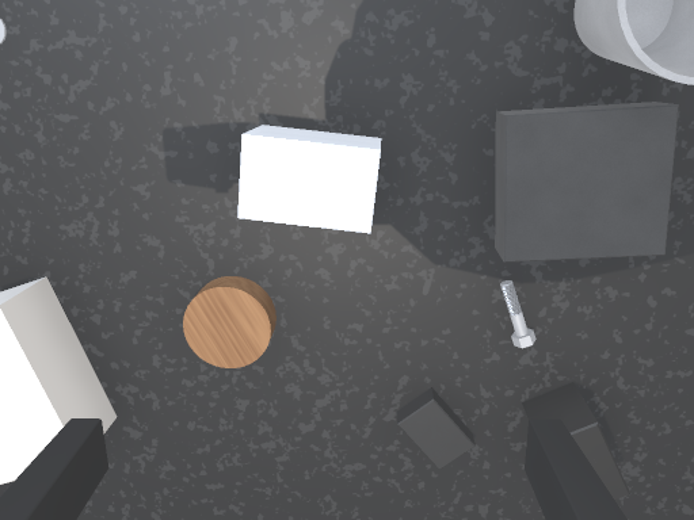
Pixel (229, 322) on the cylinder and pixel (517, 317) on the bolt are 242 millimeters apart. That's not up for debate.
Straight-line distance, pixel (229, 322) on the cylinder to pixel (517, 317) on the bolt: 242 millimeters.
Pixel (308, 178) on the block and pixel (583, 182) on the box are 202 millimeters apart.
